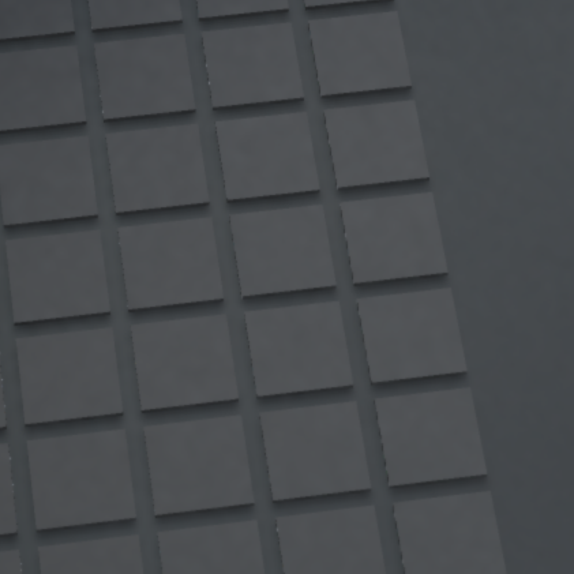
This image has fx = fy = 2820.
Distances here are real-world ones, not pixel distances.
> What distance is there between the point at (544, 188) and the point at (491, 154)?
1.1 centimeters
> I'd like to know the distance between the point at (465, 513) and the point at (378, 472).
1.6 centimeters
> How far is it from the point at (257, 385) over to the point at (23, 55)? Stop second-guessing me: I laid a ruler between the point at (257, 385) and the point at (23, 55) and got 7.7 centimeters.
7.7 centimeters
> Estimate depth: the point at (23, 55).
49.5 centimeters
